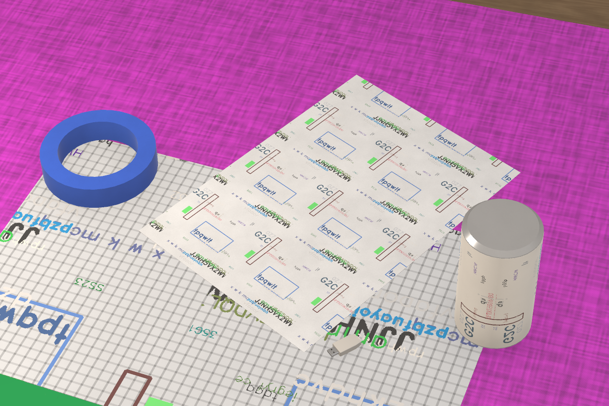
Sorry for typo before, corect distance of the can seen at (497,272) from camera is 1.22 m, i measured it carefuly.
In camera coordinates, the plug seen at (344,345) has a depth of 1.29 m.
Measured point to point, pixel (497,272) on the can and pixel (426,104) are 0.33 m apart.
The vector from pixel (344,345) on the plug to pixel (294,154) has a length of 0.25 m.
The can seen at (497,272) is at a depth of 1.22 m.
